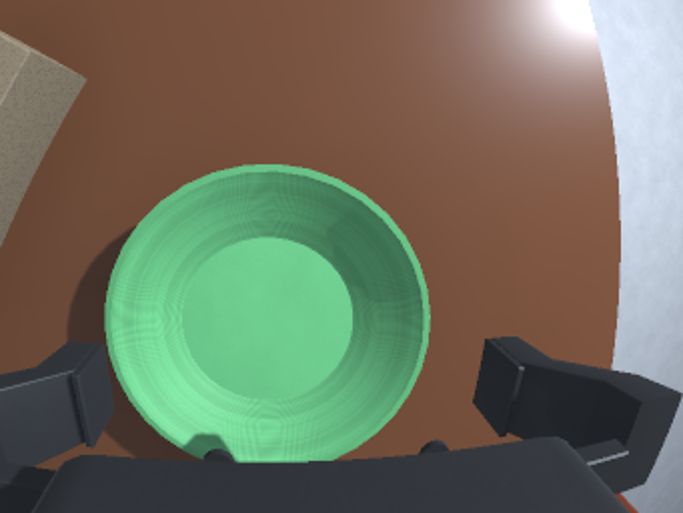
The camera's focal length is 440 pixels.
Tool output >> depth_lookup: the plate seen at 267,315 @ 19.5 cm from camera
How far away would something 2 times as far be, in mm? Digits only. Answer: 390
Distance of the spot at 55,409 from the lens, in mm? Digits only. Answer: 83
